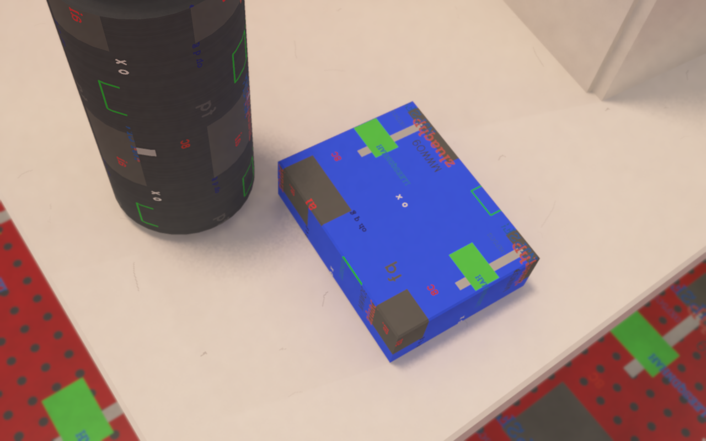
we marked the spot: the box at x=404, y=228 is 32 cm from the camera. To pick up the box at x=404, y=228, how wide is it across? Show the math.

Depth ≈ 32.0 cm (your figure)
Endpoints: (329, 270), (473, 175)
Apparent span = sqrt((473 - 329)^2 + (270 - 175)^2) = 173 px
Focal length ≈ 770 px
Physical span = depth * apparent span / focal length = 32.0 * 173 / 770 = 7.2 cm
